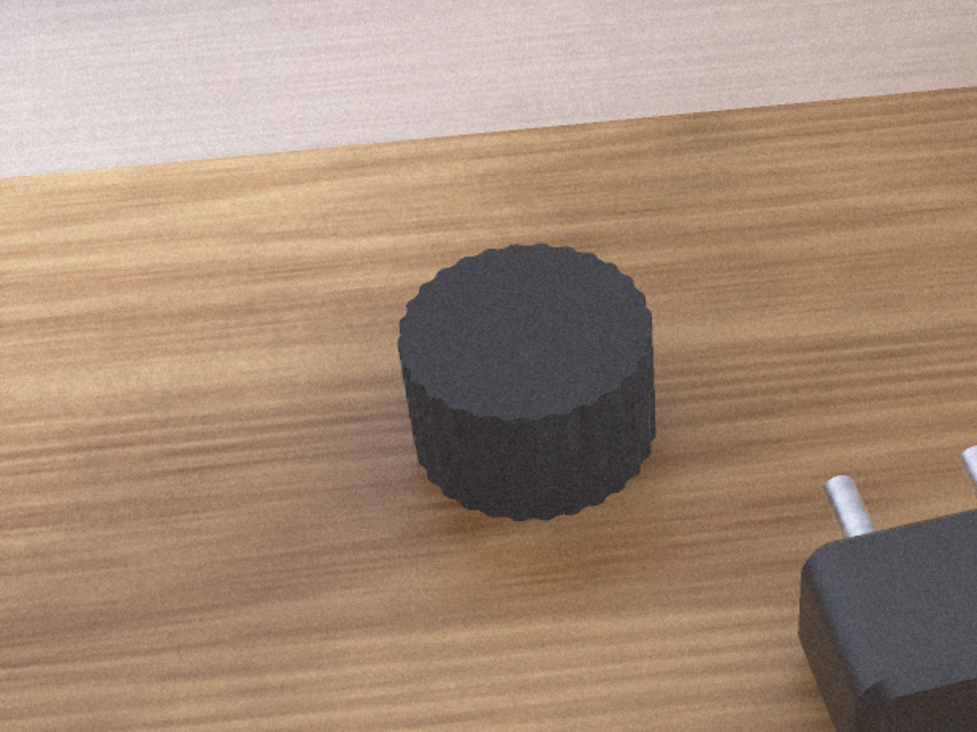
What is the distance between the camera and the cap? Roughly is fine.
About 25cm.
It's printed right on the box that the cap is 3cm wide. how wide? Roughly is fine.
3cm.
